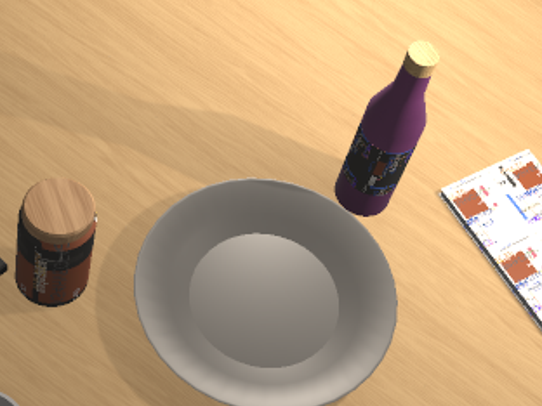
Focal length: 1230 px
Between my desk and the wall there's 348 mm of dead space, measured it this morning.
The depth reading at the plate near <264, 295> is 1202 mm.
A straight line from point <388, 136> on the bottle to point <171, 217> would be 227 mm long.
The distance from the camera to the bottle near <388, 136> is 1166 mm.
